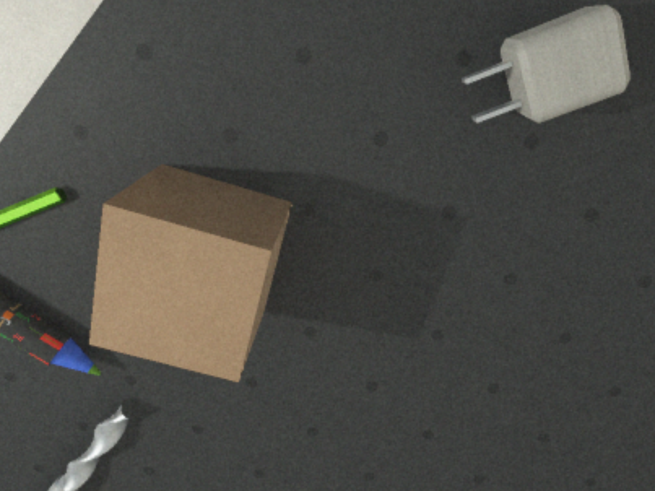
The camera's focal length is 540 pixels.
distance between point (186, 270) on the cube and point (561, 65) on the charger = 12.8 cm
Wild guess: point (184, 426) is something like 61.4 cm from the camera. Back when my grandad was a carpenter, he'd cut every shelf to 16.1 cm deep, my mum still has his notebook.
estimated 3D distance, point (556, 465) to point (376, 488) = 8.9 cm
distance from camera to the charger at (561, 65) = 16.1 cm
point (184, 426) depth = 25.5 cm
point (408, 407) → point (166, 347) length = 11.7 cm
